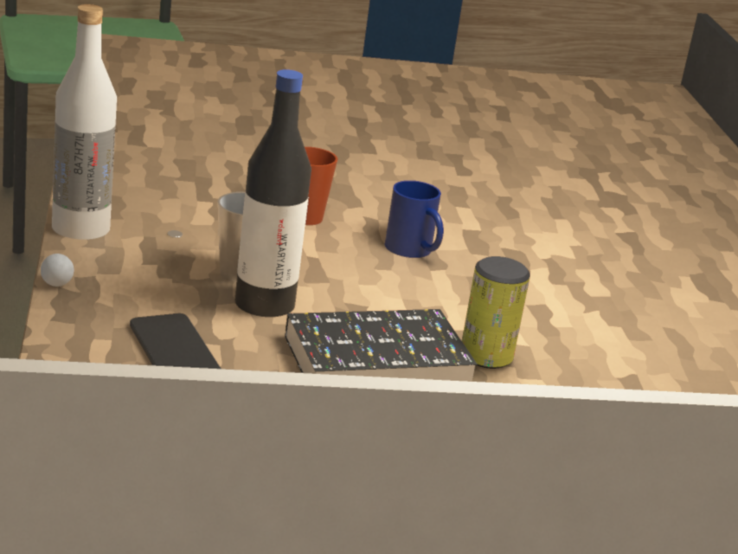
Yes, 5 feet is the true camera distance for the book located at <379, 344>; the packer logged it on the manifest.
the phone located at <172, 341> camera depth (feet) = 5
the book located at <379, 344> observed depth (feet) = 5
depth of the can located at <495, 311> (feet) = 5
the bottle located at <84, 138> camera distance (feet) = 5
